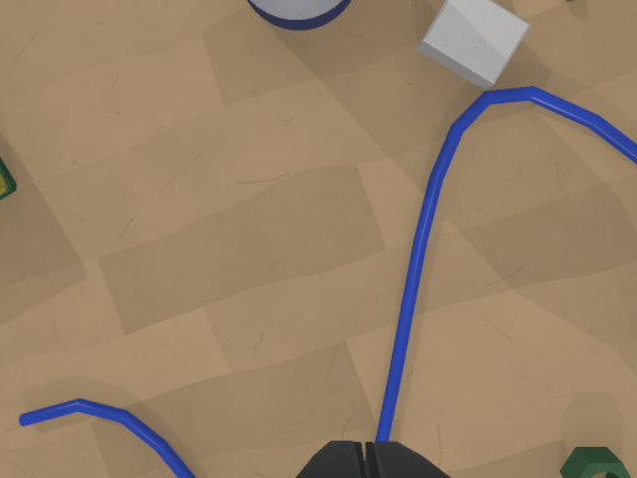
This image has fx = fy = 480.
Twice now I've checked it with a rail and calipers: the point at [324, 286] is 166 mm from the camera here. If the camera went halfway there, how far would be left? 83 mm.
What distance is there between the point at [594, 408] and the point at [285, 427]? 109 mm.
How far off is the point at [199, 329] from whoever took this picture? 170 mm.
